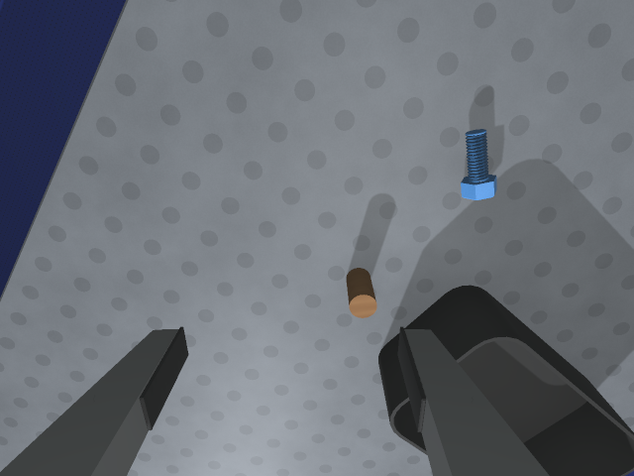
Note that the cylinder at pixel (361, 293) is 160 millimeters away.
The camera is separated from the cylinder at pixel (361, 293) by 160 millimeters.
